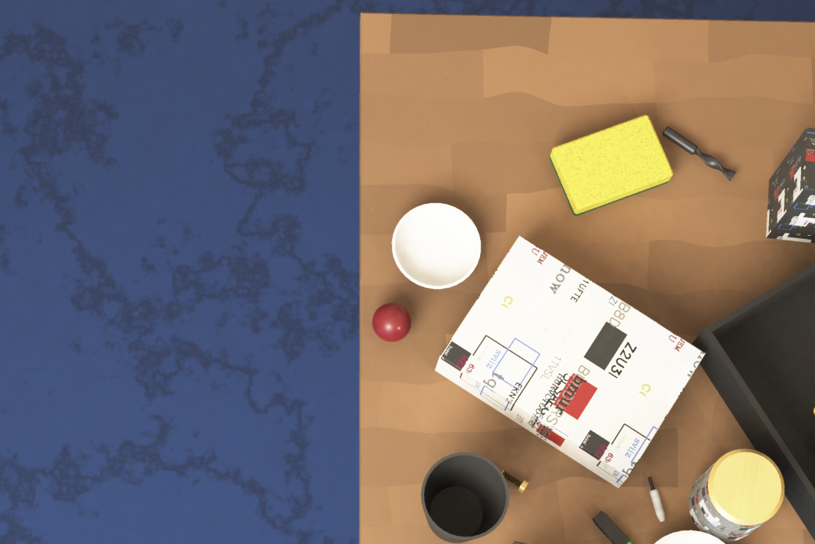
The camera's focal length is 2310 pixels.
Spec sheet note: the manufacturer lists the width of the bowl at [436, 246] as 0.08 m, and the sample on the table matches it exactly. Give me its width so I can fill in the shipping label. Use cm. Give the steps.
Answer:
Physical span ≈ 8.0 cm (from the question)
Answer: 8.0 cm
